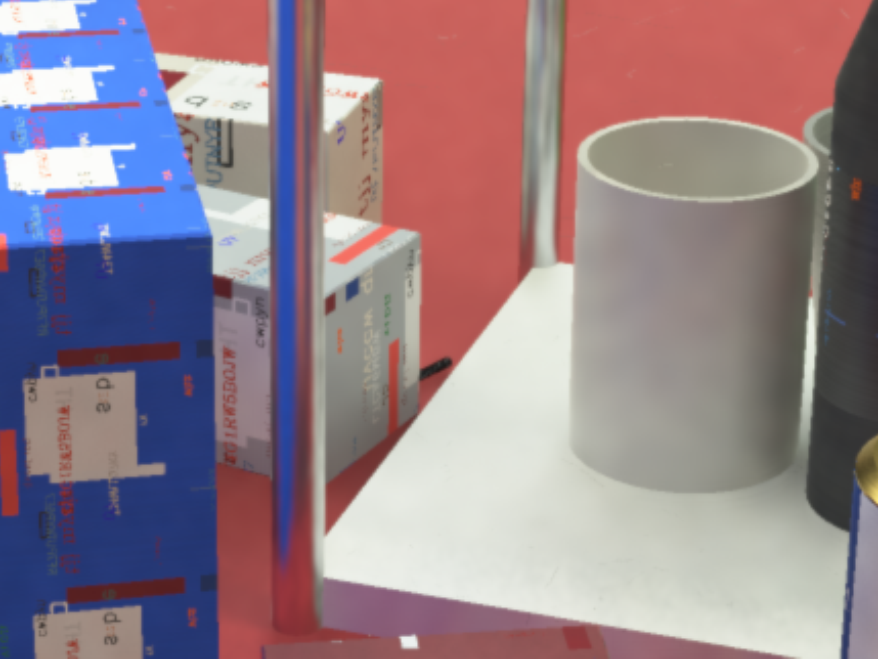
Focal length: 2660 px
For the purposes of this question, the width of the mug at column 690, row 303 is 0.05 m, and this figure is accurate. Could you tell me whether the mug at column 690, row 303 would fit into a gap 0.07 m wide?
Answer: Yep.
